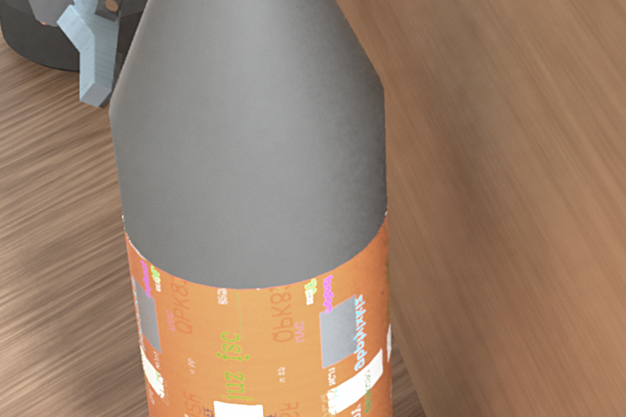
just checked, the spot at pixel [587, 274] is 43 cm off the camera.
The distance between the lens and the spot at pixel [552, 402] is 48 cm.
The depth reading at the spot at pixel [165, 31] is 46 cm.
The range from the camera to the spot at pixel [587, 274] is 43 cm.
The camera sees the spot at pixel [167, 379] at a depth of 52 cm.
